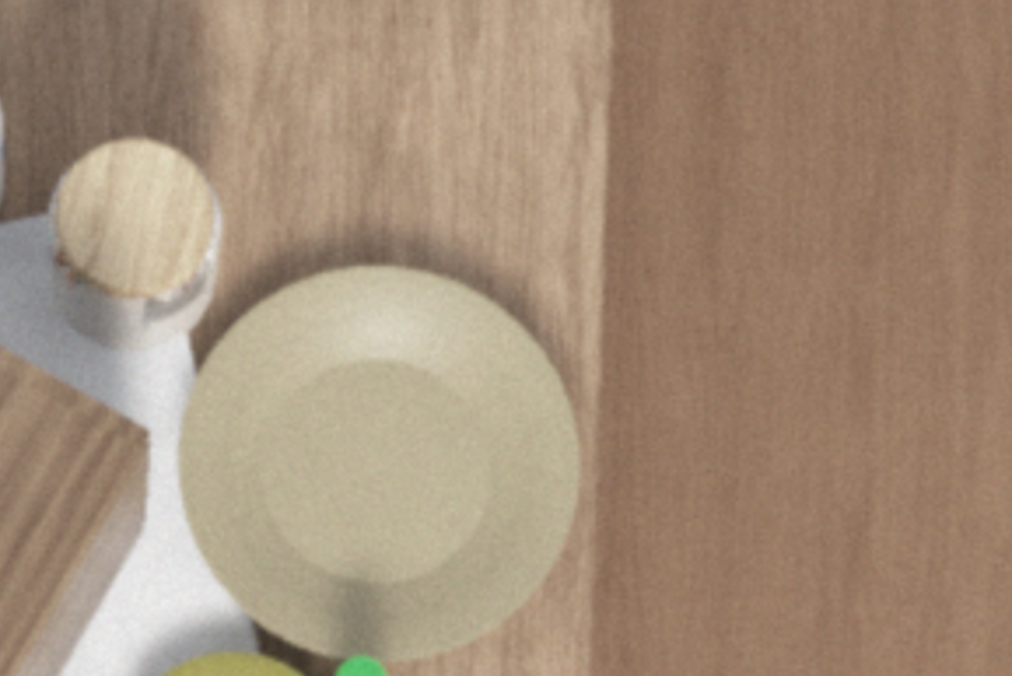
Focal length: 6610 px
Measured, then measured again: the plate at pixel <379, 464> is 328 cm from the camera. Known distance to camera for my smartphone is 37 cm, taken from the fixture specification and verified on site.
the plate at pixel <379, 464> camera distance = 328 cm
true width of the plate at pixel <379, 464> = 20 cm
